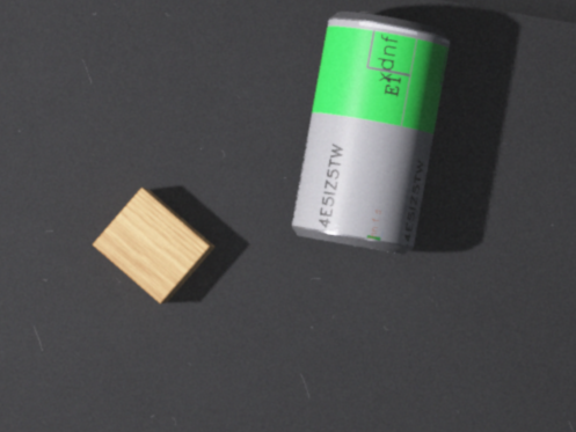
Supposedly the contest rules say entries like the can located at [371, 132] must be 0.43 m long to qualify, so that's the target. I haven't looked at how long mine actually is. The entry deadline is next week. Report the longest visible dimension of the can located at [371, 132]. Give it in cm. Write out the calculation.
Distance from the camera ~ 147.9 cm
Edge pixels: (351, 245), (391, 18)
Apparent span = sqrt((391 - 351)**2 + (245 - 18)**2) = 230 px
Focal length ~ 2810 px
Real span = distance from the camera * apparent span / focal length = 147.9 * 230 / 2810 = 12.1 cm
